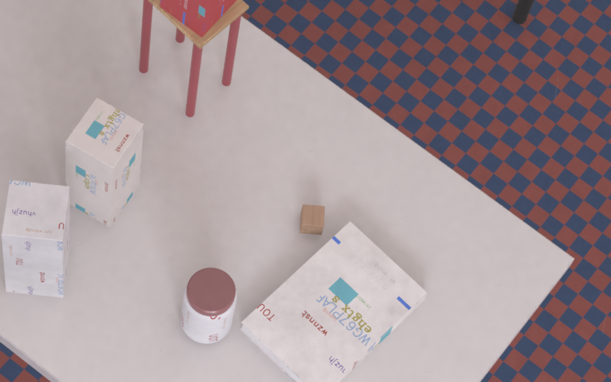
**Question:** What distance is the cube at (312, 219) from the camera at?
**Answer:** about 271 cm

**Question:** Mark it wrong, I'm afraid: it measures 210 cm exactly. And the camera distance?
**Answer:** 210 cm

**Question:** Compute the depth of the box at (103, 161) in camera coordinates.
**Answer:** about 197 cm

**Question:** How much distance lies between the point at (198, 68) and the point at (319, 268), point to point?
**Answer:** about 24 cm

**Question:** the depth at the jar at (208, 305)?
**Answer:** about 198 cm

